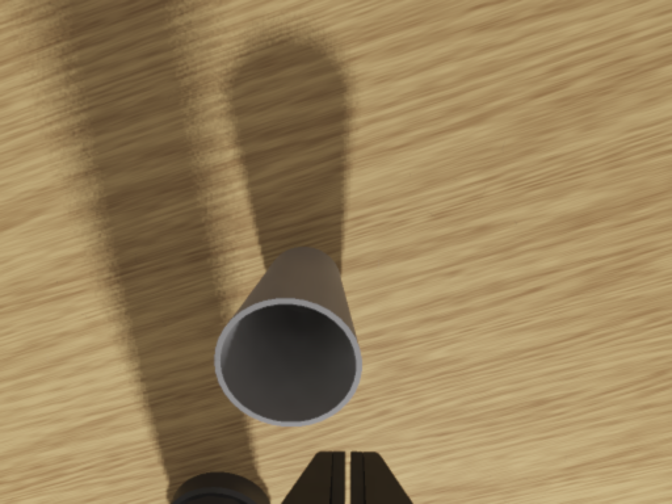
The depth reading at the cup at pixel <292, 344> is 13 in.
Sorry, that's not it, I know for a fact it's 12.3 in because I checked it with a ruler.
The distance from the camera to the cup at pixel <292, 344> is 12.3 in.
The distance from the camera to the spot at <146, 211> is 12.9 in.
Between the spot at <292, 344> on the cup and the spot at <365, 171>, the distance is 4.7 in.
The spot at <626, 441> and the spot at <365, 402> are 8.1 in apart.
